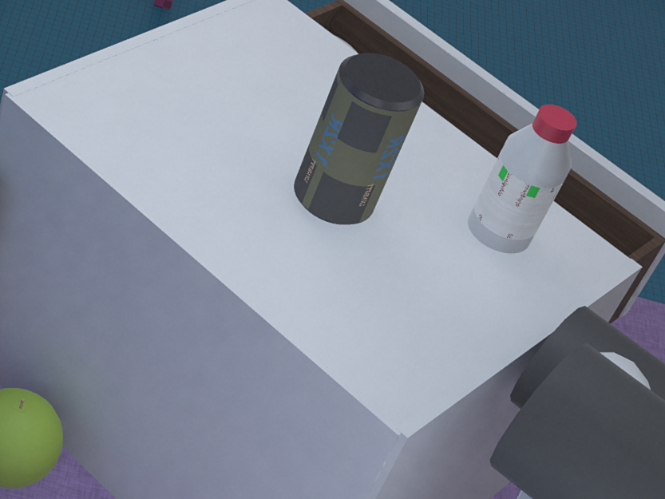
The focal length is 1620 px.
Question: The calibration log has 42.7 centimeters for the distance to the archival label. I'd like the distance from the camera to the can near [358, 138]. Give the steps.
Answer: Real span ≈ 13.3 cm
Endpoints: (326, 220), (391, 58)
Span in pixels = √((391 - 326)² + (220 - 58)²) = 175 px
Distance = focal length · real span / span in pixels = 1620 · 13.3 / 175 = 123.1 cm
